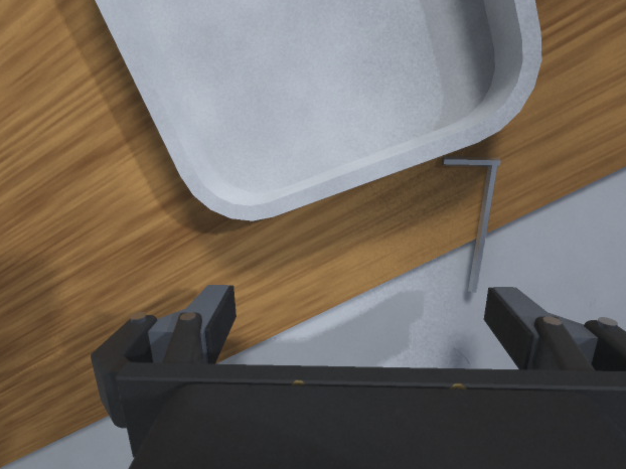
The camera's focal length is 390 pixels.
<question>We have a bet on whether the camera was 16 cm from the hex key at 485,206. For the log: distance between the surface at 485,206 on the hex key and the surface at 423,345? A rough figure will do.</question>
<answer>7 cm</answer>
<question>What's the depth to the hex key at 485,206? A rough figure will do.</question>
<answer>15 cm</answer>
